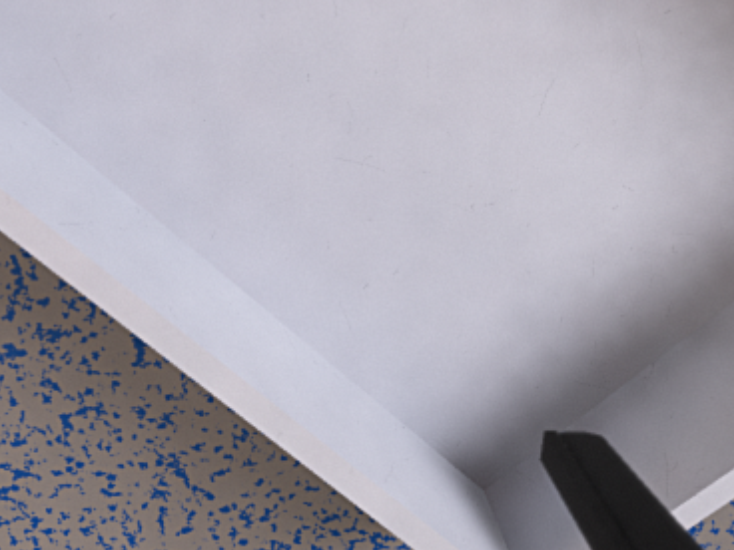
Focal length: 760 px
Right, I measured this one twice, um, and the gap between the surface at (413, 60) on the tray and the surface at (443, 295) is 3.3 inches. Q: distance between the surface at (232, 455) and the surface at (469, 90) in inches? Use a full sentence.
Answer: The straight-line distance between the surface at (232, 455) and the surface at (469, 90) is 6.5 inches.
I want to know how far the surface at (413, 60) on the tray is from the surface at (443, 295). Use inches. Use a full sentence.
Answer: Measured point to point, the surface at (413, 60) on the tray and the surface at (443, 295) are 3.3 inches apart.
